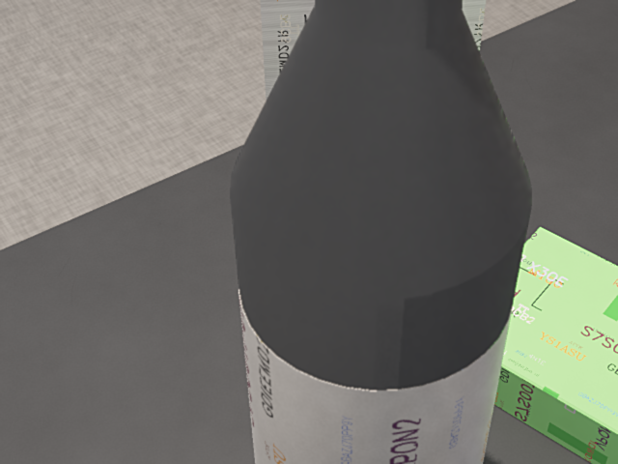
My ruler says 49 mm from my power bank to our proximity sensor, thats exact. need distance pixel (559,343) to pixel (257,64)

My estimate is 1715 mm.

